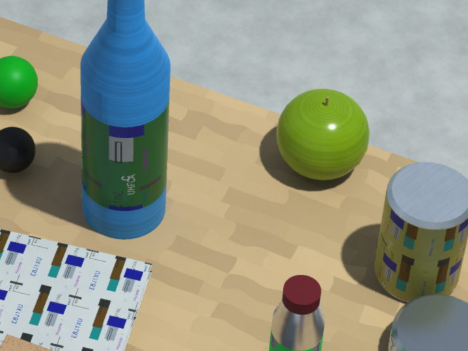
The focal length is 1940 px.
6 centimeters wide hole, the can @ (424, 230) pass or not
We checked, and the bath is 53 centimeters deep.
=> No
